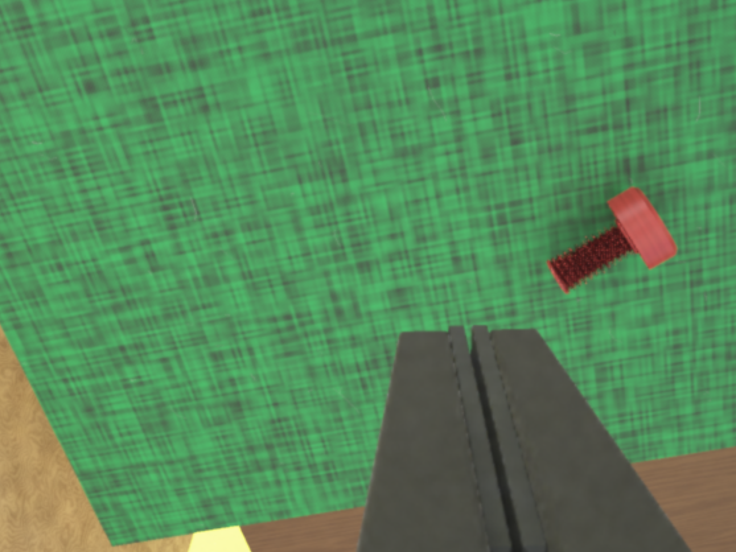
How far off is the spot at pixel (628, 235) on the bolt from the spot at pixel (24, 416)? The 3D distance between the spot at pixel (628, 235) on the bolt and the spot at pixel (24, 416) comes to 60.9 centimeters.
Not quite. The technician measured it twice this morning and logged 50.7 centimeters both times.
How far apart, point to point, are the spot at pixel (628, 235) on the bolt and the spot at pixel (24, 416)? The distance from the spot at pixel (628, 235) on the bolt to the spot at pixel (24, 416) is 50.7 centimeters.
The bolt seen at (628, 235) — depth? The distance between the lens and the bolt seen at (628, 235) is 29.1 centimeters.
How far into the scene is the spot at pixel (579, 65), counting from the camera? In camera coordinates, the spot at pixel (579, 65) has a depth of 28.4 centimeters.
